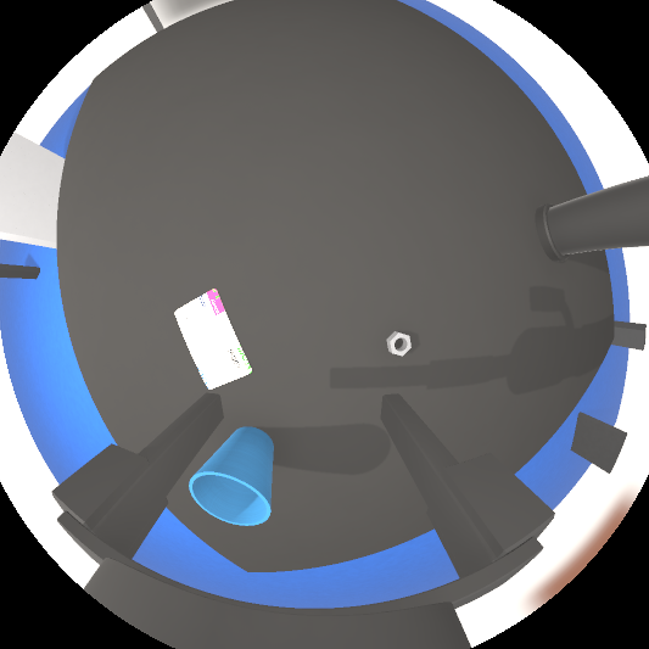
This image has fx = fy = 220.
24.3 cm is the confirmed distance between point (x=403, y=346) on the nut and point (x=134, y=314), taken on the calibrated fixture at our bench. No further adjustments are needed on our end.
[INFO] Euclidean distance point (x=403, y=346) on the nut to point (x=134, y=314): 24.3 cm
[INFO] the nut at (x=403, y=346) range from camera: 16.8 cm
